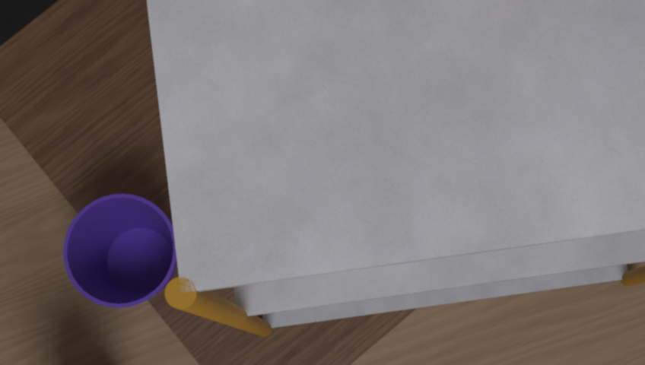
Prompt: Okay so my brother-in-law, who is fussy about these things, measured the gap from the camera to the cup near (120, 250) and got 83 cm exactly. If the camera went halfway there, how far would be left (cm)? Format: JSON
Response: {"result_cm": 41.5}

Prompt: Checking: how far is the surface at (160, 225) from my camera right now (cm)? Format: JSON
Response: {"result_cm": 79.5}

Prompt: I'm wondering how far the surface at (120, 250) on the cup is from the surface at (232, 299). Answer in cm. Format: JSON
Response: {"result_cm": 8.9}

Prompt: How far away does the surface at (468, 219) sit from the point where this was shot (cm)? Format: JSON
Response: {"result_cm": 39.1}

